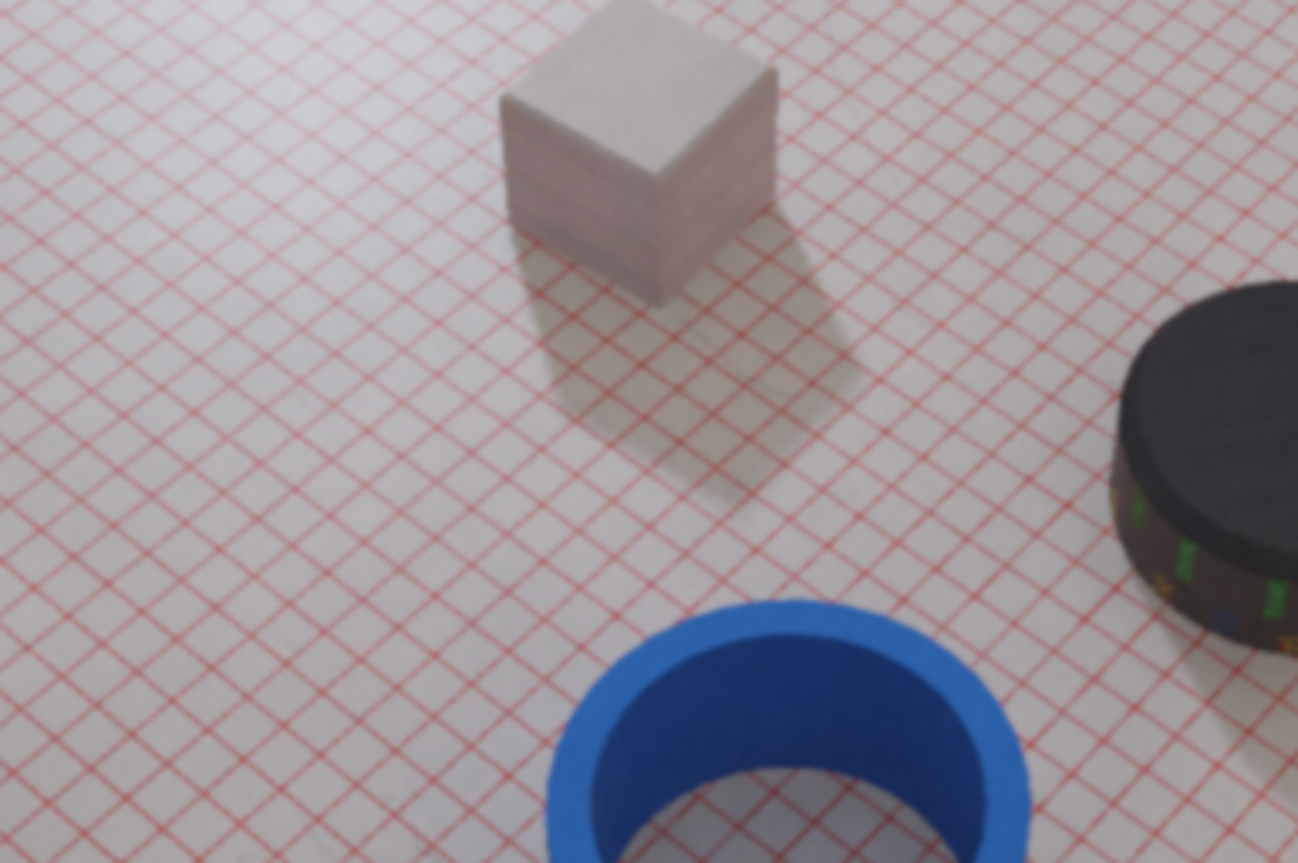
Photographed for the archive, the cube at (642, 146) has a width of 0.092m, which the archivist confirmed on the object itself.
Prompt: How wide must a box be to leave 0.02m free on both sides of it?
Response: 0.132m

